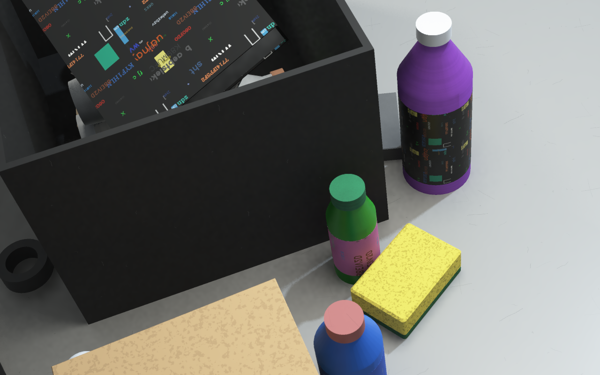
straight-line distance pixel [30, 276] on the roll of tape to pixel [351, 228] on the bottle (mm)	318
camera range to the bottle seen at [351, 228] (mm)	771
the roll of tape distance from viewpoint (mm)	866
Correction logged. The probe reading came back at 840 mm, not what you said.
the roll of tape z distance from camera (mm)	840
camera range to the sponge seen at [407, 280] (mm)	771
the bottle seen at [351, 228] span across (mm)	41
